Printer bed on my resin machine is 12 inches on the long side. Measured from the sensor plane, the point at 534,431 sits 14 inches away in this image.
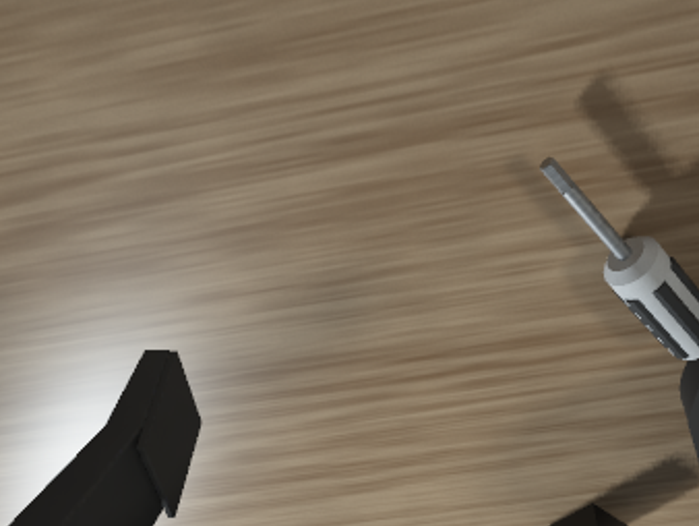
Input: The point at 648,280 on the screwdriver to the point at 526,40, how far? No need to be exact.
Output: 4 inches
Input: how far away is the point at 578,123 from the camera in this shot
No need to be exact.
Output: 10 inches
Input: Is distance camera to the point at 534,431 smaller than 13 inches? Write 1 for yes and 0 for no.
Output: 0
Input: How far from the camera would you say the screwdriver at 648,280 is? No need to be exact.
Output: 10 inches
